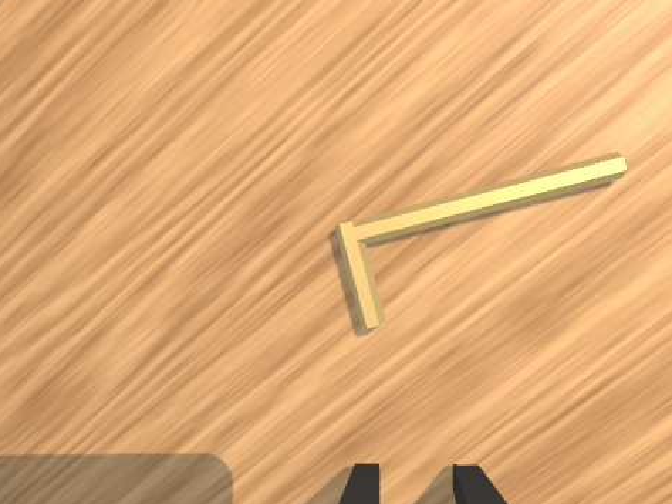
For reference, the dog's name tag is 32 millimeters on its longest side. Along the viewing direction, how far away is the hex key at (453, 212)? Approximately 99 millimeters
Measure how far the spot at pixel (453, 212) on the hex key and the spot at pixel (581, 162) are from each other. Approximately 30 millimeters
